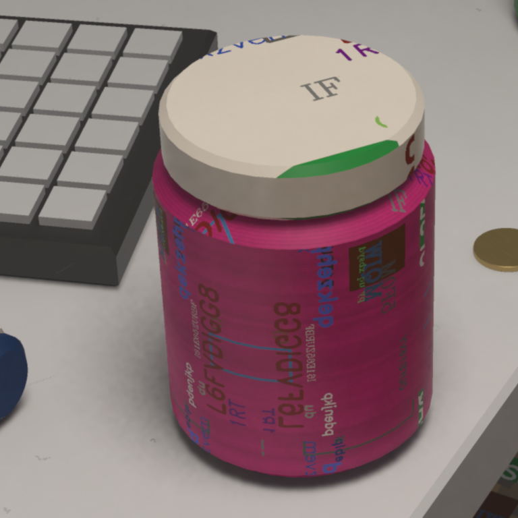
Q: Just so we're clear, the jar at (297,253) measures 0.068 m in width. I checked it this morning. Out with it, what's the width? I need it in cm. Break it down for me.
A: True size: about 6.8 cm (from the question)
Answer: 6.8 cm
